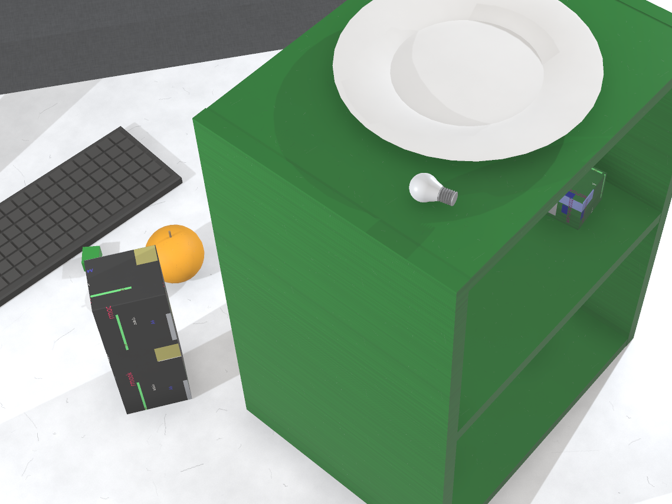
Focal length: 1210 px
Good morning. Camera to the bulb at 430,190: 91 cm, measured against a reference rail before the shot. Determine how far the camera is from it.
91 cm
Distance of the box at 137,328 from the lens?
124 cm
